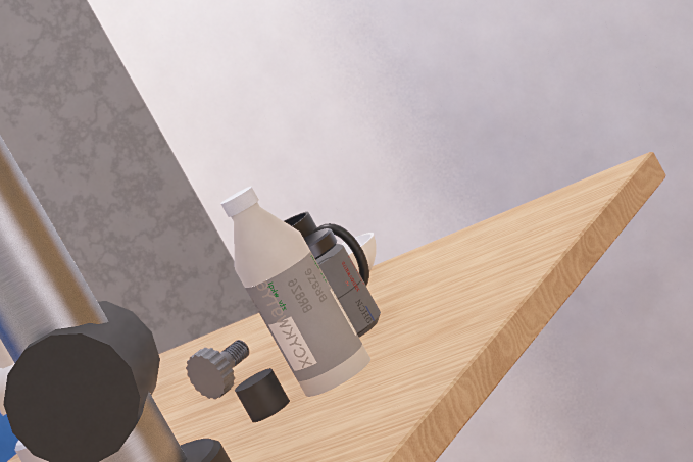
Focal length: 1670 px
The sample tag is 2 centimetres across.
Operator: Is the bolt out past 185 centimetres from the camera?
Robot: Nope
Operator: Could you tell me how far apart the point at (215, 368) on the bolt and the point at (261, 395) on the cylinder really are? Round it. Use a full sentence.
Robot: Between the point at (215, 368) on the bolt and the point at (261, 395) on the cylinder, the distance is 17 centimetres.
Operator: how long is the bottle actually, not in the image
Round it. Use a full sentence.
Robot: The overall length of the bottle works out to 18 centimetres.
